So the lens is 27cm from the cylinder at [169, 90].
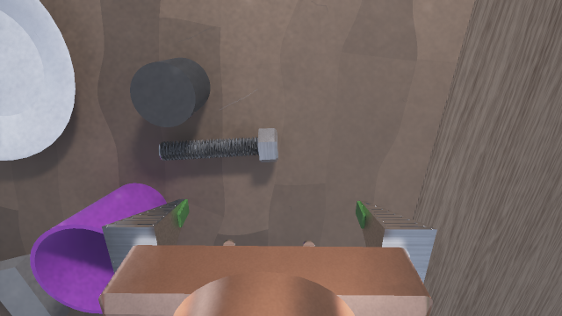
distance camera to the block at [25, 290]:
40cm
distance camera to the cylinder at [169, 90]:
27cm
